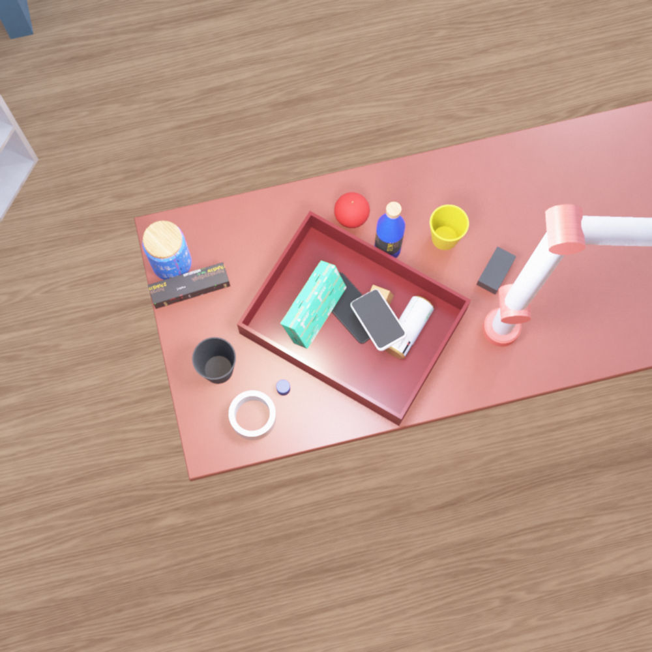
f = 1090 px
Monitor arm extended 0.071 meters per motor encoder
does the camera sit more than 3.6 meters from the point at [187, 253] No.
